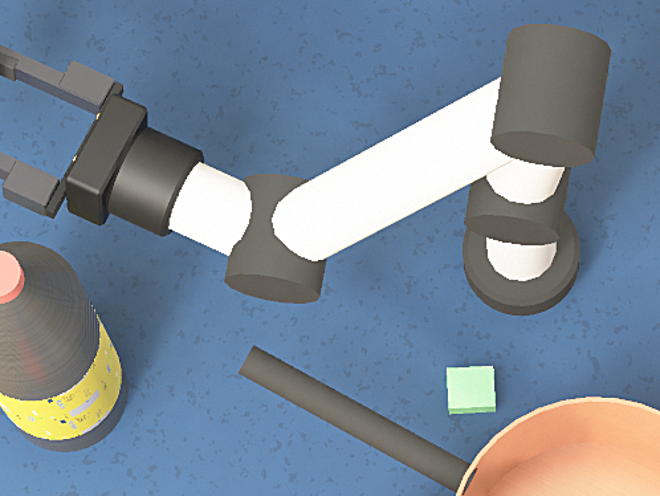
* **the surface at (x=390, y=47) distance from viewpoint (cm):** 236
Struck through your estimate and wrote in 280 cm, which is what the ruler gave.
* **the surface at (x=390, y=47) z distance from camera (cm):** 280
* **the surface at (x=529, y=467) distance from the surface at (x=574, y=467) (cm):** 4
